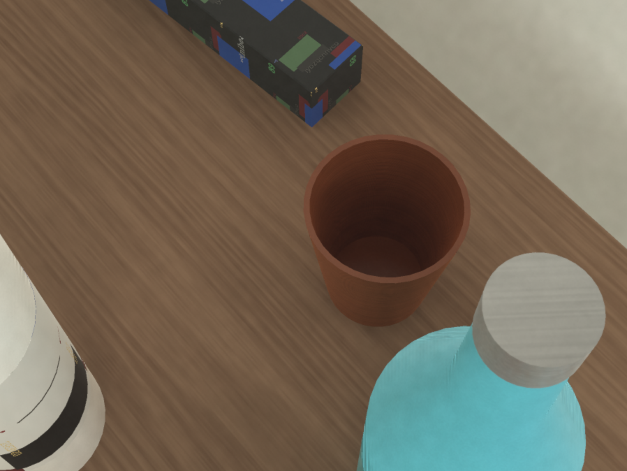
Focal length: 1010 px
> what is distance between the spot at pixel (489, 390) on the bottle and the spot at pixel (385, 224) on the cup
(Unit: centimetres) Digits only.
30.7
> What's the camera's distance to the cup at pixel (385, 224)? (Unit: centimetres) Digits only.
57.2
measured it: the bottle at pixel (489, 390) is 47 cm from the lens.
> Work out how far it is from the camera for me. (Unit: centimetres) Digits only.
47
